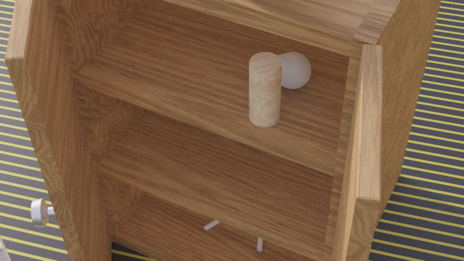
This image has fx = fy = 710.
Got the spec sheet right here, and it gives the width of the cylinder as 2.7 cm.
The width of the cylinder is 2.7 cm.
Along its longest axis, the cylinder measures 6.9 cm.
